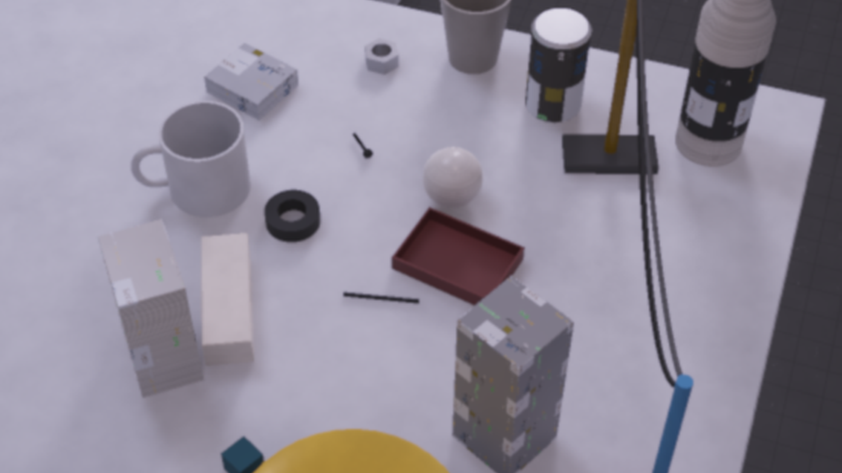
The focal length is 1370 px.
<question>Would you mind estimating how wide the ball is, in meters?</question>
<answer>0.06m.</answer>
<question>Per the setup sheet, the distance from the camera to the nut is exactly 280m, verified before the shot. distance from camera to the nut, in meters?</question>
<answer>I think there's been a mix-up: it looks like 1.68m, not 280m.</answer>
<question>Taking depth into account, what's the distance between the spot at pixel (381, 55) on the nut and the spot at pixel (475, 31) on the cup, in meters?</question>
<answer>0.14m.</answer>
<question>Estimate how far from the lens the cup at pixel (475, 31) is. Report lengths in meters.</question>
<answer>1.59m.</answer>
